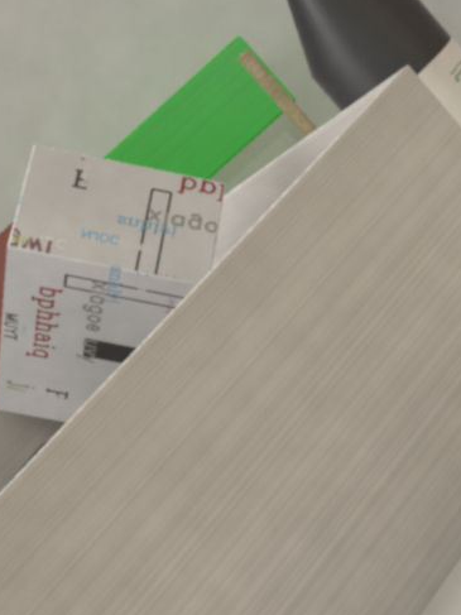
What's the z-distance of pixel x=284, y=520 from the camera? 68.9 cm
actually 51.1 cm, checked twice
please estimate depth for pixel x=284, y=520 51.1 cm
